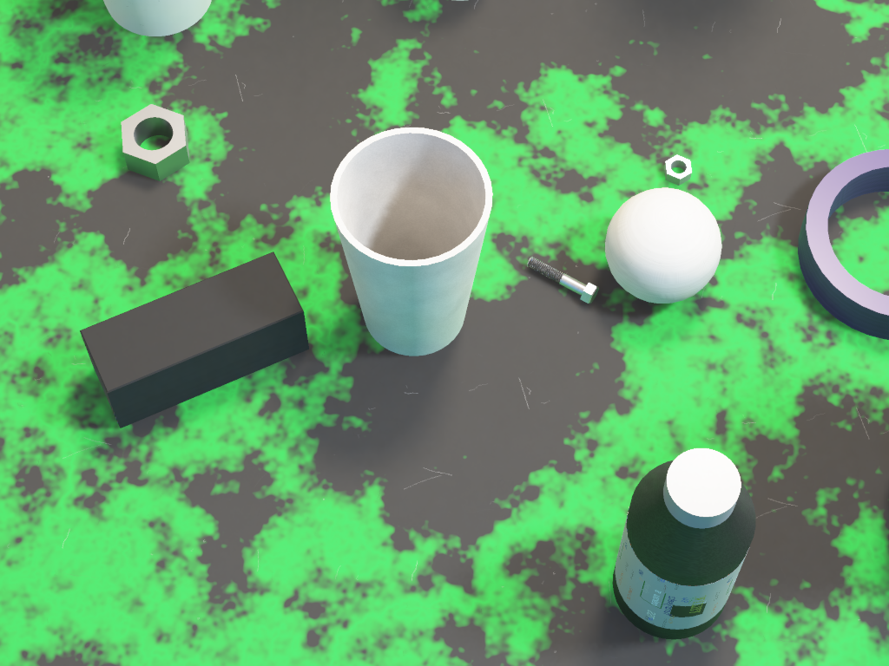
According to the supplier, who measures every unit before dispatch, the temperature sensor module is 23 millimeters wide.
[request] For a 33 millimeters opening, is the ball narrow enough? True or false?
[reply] False
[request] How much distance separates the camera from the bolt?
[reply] About 927 millimeters.
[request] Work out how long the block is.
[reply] 100 millimeters or so.
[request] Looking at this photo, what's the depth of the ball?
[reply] About 884 millimeters.
